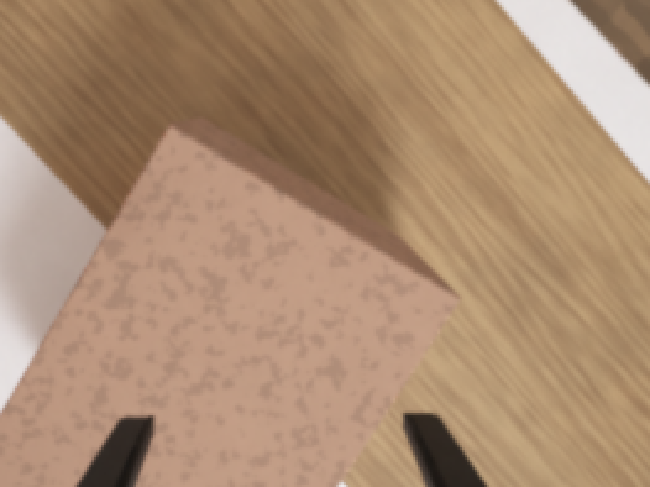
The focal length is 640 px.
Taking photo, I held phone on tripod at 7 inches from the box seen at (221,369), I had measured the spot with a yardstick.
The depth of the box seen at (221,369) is 7 inches.
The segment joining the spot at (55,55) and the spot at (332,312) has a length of 6 inches.
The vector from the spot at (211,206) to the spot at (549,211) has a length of 6 inches.
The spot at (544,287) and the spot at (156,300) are 7 inches apart.
